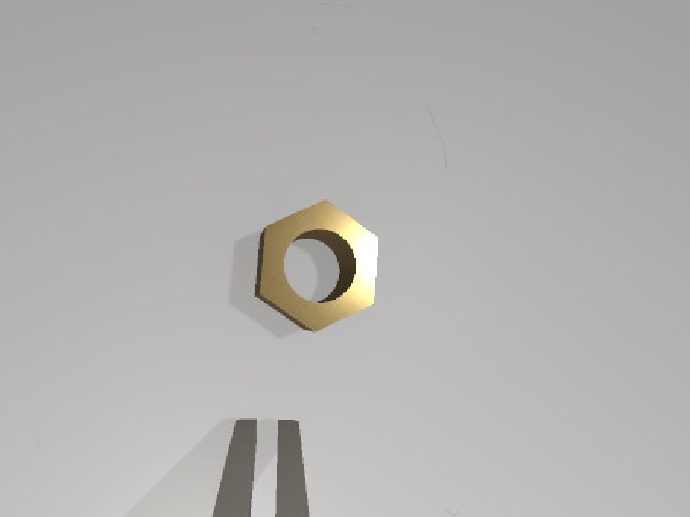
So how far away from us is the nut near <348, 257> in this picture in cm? 15.6
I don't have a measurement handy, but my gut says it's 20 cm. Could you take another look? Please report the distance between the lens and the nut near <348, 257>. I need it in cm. 15.6
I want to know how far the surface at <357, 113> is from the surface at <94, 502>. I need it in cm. 17.3
